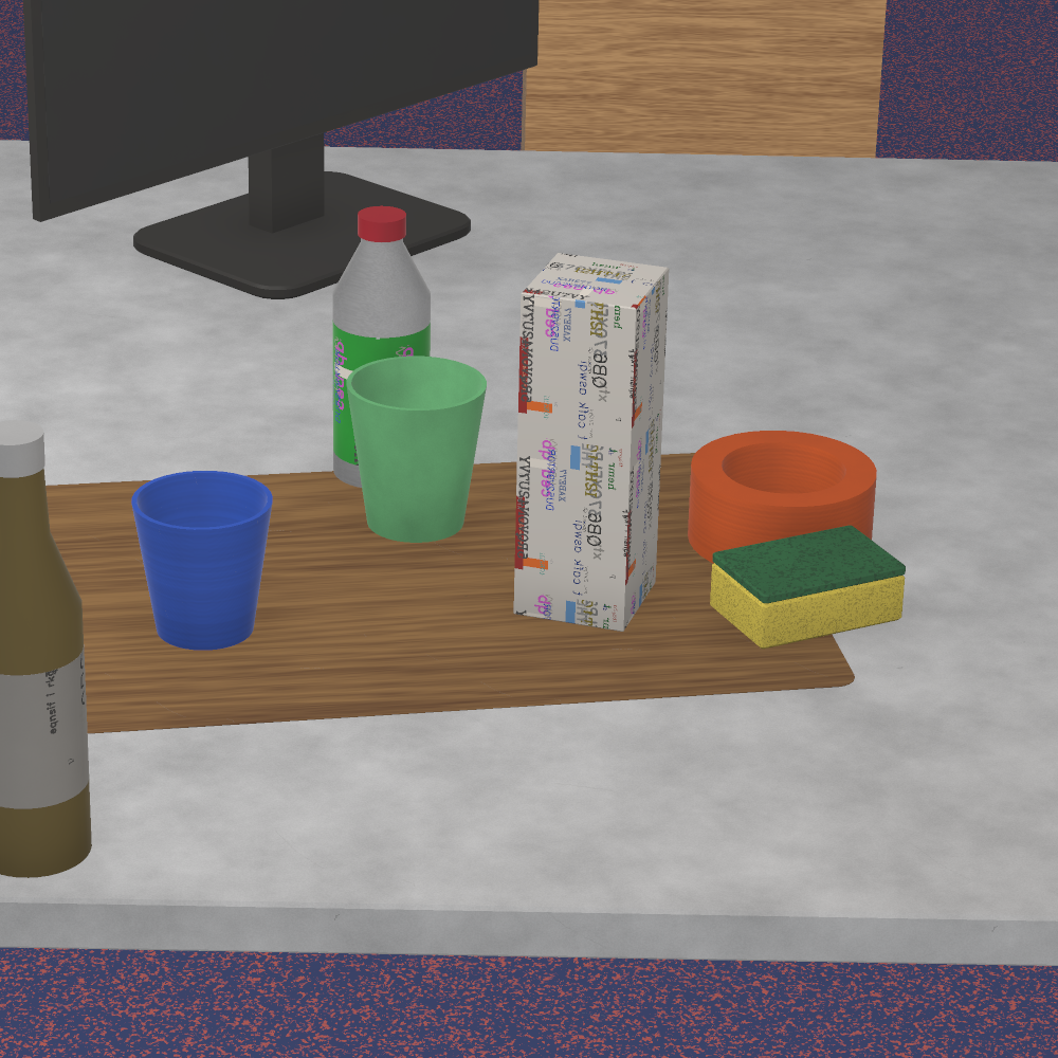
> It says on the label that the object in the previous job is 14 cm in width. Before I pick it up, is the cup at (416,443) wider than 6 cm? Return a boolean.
true
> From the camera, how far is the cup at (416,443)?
197 cm.
